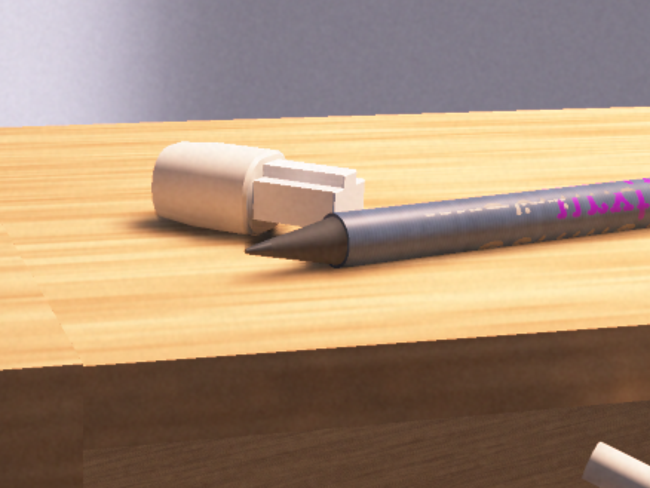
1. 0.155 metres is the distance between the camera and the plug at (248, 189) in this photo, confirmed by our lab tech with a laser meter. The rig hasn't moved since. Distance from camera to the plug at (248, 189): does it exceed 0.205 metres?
no
